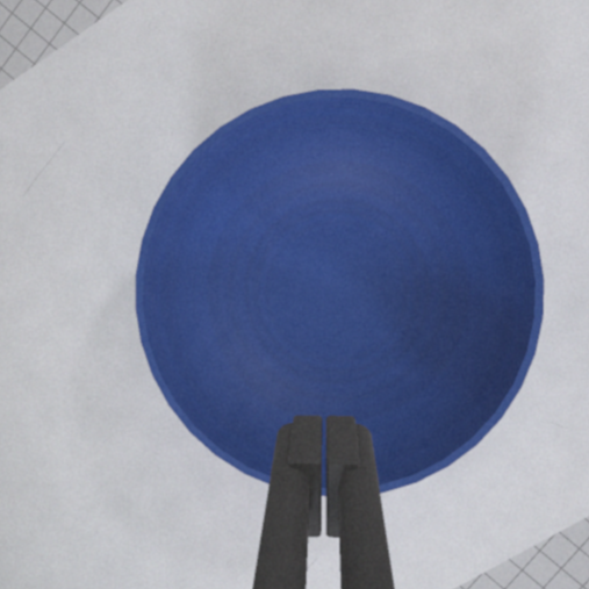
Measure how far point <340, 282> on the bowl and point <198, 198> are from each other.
approximately 7cm
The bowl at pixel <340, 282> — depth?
approximately 23cm
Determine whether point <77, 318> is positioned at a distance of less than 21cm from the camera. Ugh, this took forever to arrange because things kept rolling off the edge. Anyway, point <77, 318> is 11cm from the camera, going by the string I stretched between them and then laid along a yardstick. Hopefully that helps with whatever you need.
yes
